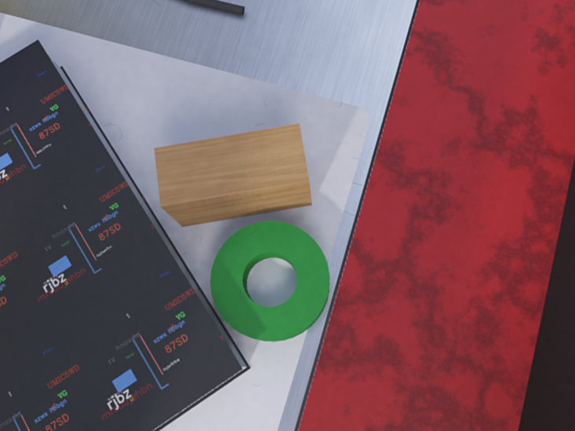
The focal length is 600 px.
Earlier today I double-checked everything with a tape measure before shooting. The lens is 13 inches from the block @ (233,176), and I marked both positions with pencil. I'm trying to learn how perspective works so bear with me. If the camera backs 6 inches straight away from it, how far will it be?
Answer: 19 inches
